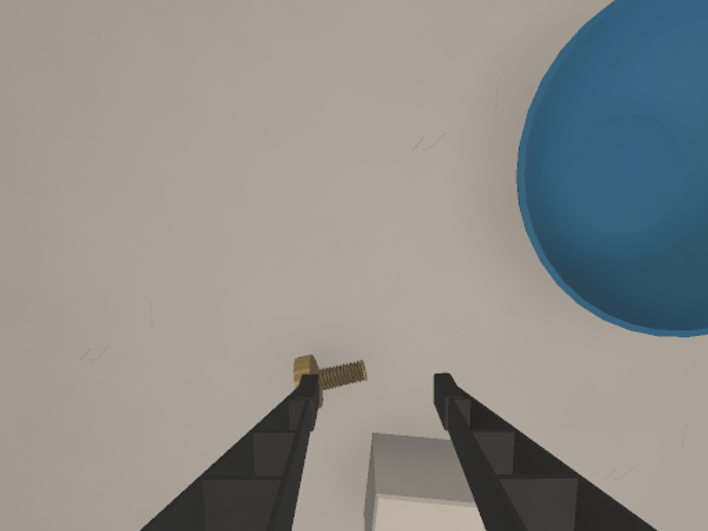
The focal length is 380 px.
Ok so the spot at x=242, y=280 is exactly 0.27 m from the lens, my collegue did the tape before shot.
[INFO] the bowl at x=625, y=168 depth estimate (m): 0.251
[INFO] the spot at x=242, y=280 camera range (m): 0.27
